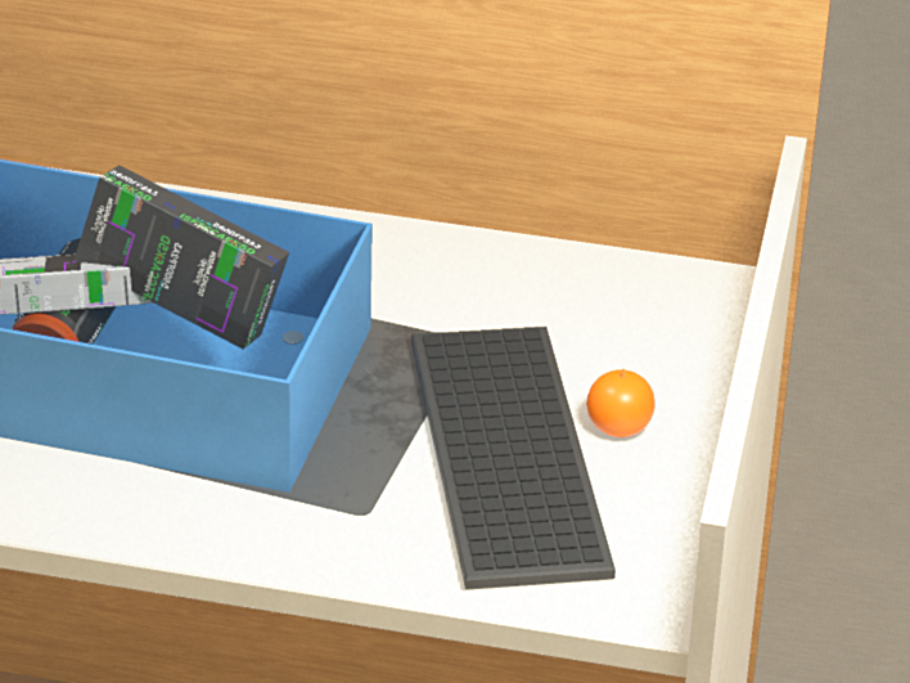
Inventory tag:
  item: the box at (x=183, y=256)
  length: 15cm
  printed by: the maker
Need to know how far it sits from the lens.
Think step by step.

True size = 15.0 cm (your figure)
Edges: (89, 209), (272, 303)
Size in the image = sqrt((272 - 89)**2 + (303 - 209)**2) = 206 px
Focal length ~ 3020 px
Depth = focal length * true size / size in the image = 3020 * 15.0 / 206 = 219.9 cm
